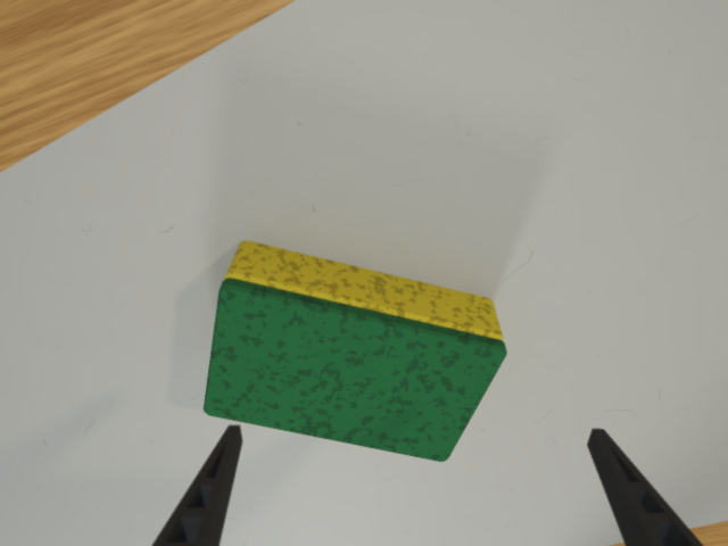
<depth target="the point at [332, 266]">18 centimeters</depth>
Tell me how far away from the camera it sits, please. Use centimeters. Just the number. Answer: 18
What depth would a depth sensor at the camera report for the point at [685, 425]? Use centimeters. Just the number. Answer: 22.5
